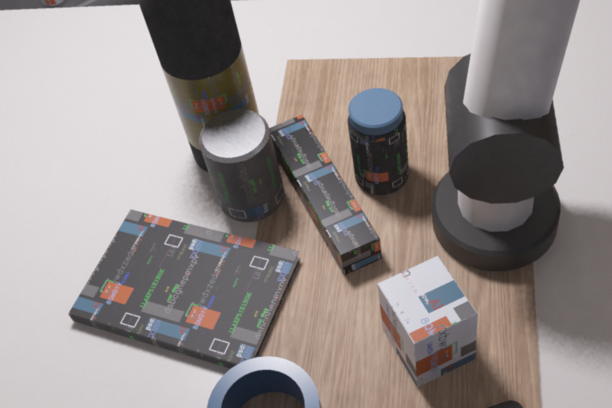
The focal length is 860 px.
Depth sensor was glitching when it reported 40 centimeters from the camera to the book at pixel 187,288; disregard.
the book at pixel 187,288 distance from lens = 89 centimeters
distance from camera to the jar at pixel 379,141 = 87 centimeters
